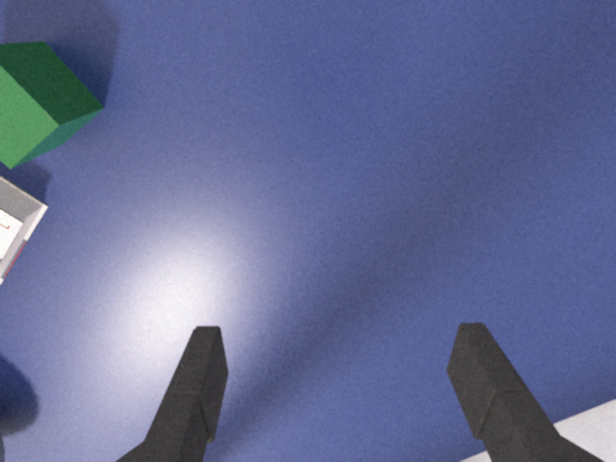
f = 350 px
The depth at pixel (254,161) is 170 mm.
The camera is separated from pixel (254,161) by 170 mm.
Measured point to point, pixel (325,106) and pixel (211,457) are 310 mm apart.
